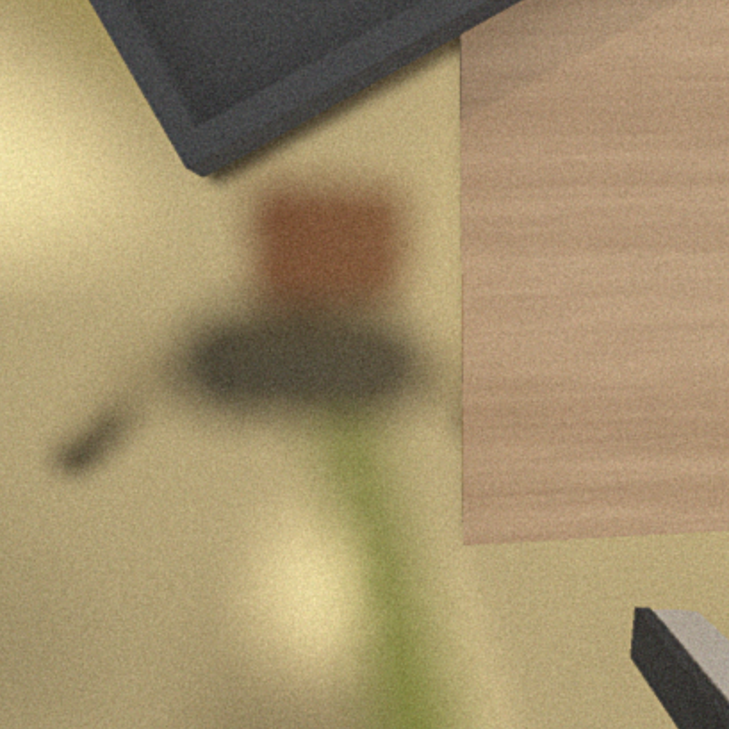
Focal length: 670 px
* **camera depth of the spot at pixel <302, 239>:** 4.5 inches
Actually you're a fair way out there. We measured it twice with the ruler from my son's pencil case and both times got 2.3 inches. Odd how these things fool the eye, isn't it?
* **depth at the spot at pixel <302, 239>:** 2.3 inches
